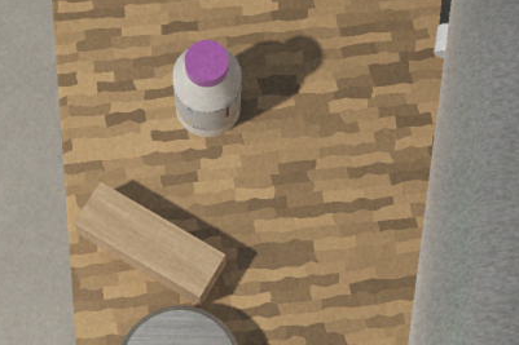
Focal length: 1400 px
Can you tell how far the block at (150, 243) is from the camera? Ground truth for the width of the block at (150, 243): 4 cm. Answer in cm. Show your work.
Actual span = 4.0 cm (from the question)
Opposite edges: (135, 268), (164, 219)
Apparent span = sqrt((164 - 135)^2 + (268 - 219)^2) = 57 px
Distance from the camera = focal length * actual span / apparent span = 1400 * 4.0 / 57 = 98.2 cm
